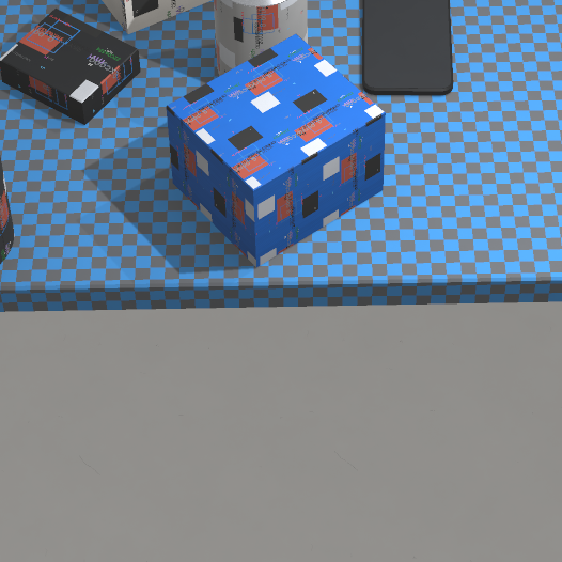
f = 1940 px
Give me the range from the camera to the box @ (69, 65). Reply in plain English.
The depth of the box @ (69, 65) is 5.1 ft.
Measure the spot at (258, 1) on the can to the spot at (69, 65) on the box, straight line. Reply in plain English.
The 3D distance between the spot at (258, 1) on the can and the spot at (69, 65) on the box comes to 0.6 ft.
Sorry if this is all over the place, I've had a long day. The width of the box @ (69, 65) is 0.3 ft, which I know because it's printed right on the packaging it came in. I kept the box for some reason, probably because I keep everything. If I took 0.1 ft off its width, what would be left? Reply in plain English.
It works out to 0.2 ft.
